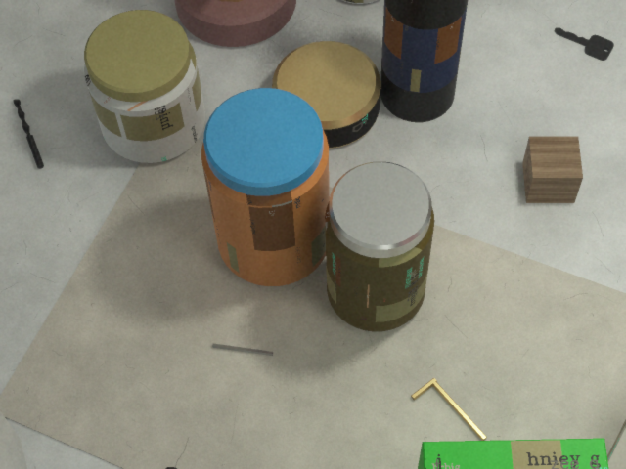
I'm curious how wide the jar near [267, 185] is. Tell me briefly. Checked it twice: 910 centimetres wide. 910 centimetres can't be right. It looks like about 8.1 centimetres.
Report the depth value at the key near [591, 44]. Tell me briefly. Looks like 96.9 centimetres.
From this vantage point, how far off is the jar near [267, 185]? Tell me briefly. 74.7 centimetres from the camera.
